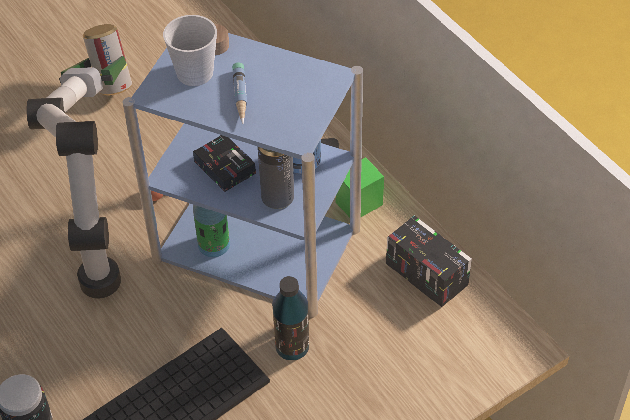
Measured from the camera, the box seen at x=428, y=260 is 7 feet away.
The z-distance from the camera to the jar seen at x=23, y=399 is 7 feet.
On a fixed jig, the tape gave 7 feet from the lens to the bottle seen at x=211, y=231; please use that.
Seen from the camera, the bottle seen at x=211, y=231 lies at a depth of 7 feet.
